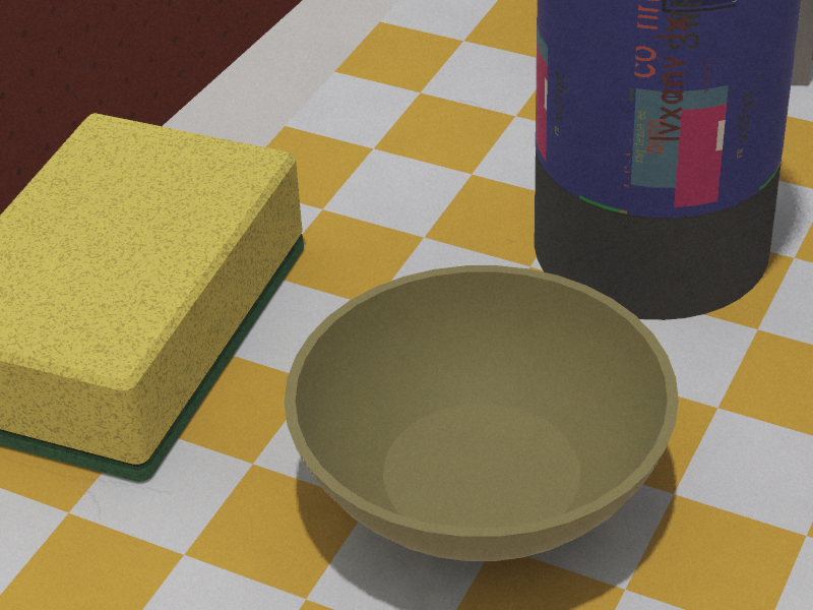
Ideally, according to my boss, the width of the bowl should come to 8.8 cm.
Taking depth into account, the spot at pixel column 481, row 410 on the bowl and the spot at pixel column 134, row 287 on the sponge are 10.6 cm apart.
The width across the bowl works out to 10.3 cm.
